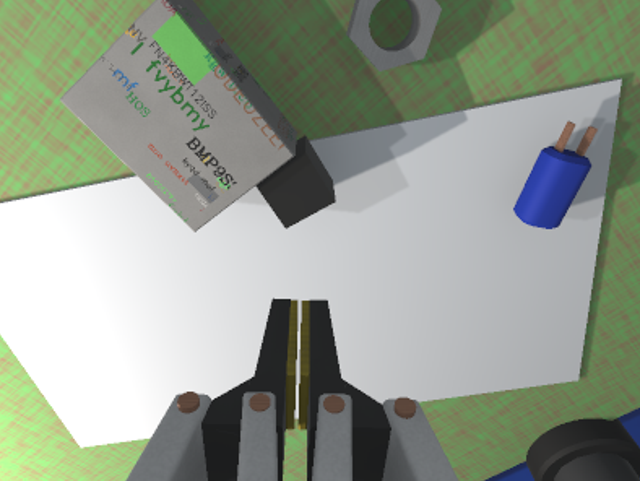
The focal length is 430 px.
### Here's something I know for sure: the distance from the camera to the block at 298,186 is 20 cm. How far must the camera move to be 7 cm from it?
13 cm

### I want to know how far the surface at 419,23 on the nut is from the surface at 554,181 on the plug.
9.8 cm

